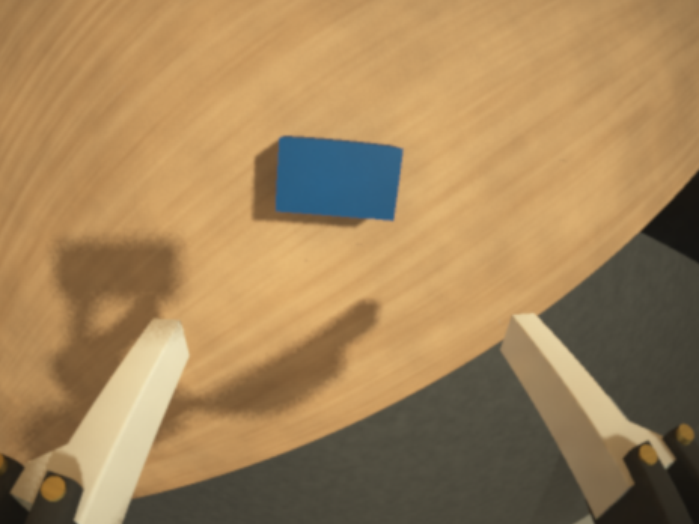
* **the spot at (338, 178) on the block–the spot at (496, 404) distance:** 161.4 cm
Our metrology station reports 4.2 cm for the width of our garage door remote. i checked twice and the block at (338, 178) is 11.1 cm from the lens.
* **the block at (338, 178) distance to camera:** 11.1 cm
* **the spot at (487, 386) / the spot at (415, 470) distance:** 62.2 cm
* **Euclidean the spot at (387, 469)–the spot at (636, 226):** 173.3 cm
